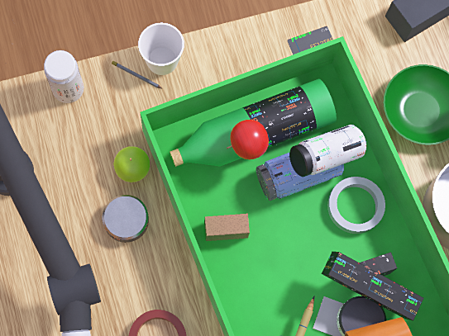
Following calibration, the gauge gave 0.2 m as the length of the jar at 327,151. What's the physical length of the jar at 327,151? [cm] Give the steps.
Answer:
Actual size ≈ 20.0 cm, as given
No estimate is needed, so the answer is 20.0 cm.
